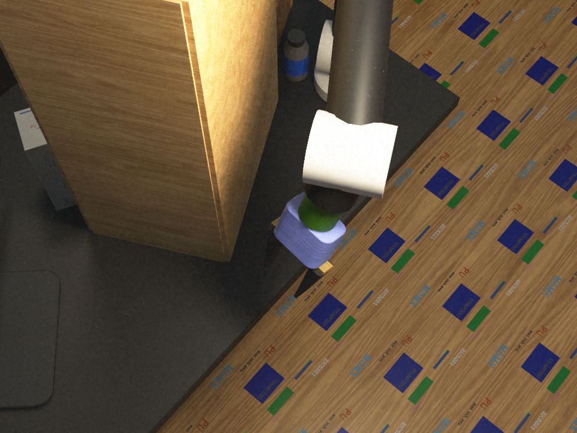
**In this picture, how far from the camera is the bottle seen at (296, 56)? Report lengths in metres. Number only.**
1.54

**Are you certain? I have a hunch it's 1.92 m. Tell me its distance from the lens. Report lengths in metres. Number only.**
1.54

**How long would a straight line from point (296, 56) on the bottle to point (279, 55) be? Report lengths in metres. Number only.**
0.1

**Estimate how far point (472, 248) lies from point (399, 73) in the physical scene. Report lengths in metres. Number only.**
0.65

